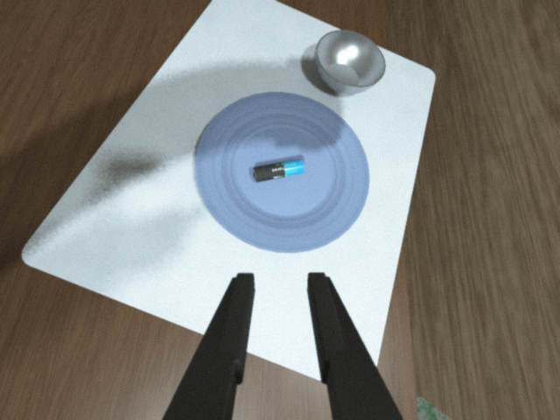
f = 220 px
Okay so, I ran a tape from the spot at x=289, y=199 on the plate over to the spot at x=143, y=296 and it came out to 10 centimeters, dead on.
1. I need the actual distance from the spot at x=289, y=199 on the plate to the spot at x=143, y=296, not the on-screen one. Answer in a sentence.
It's 10 centimeters, as stated.
